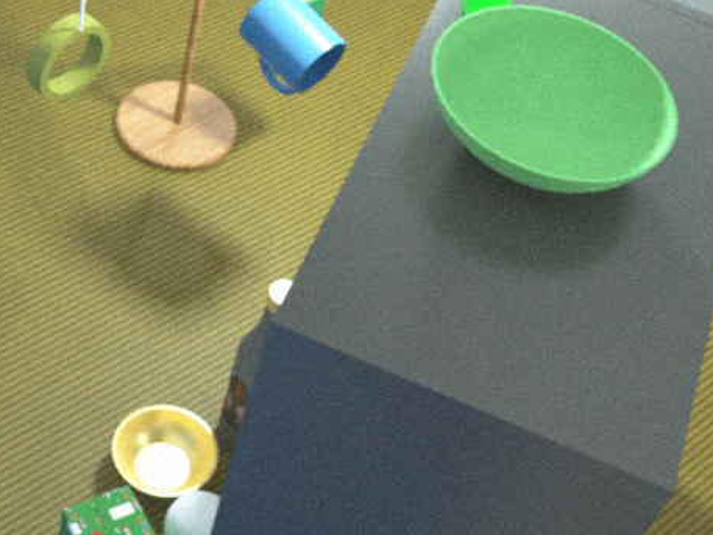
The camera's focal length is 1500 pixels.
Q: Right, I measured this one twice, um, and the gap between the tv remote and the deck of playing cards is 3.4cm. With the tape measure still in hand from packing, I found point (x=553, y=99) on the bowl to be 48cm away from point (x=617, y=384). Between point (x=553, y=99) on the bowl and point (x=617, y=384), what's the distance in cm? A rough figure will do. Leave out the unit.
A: 48
